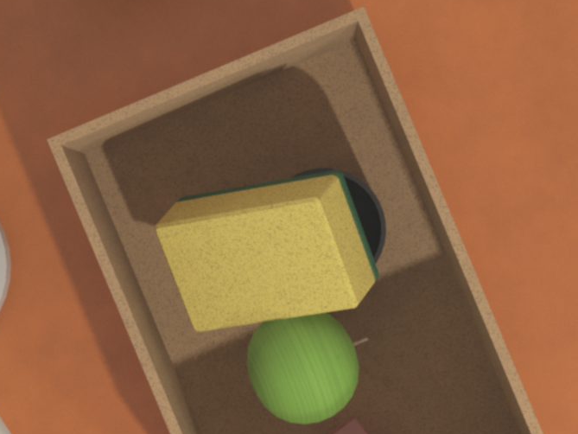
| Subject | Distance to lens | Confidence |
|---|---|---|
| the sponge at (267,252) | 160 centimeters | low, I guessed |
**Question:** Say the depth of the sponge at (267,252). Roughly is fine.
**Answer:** 185 centimeters

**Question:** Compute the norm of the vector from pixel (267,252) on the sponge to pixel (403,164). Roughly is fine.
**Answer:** 17 centimeters

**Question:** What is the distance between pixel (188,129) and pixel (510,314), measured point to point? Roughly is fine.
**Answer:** 24 centimeters

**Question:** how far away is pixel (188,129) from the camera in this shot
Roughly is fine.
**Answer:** 199 centimeters

